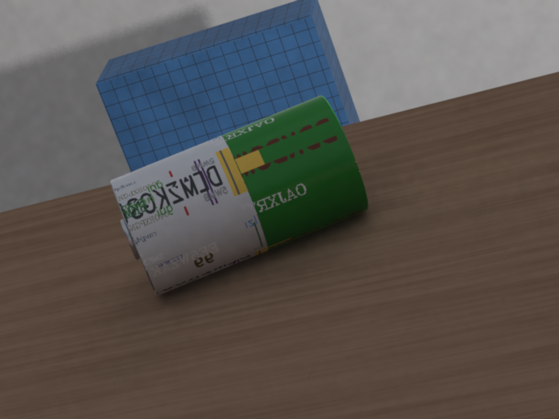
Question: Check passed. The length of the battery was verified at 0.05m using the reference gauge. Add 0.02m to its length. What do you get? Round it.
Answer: 0.07m

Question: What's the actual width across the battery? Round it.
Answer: ~0.03m

